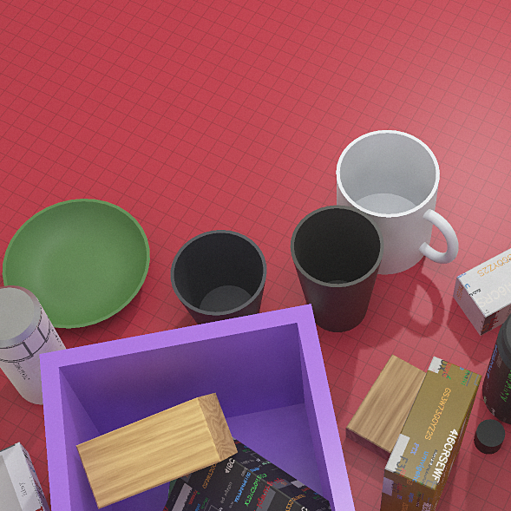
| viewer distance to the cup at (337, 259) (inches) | 38 |
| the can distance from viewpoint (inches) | 32 |
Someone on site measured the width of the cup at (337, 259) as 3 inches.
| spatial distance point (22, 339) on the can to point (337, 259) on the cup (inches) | 12 |
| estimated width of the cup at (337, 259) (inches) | 3 |
